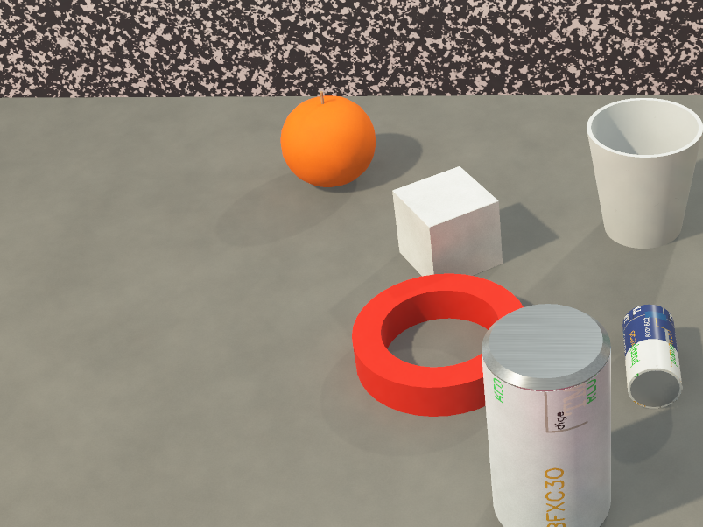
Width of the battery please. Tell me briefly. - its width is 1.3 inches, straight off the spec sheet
1.3 inches
